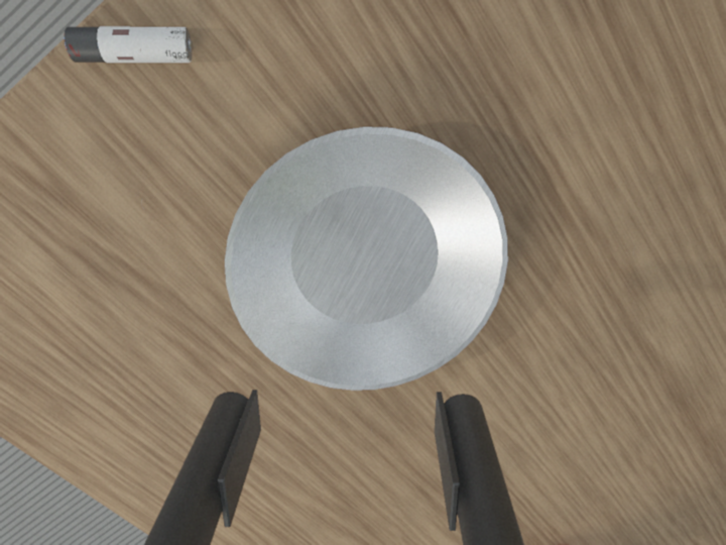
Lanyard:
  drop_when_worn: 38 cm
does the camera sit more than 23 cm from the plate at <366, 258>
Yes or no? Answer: Yes.
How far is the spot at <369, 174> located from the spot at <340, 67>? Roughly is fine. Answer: roughly 5 cm
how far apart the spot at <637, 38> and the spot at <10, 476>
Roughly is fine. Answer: Looks like 160 cm.
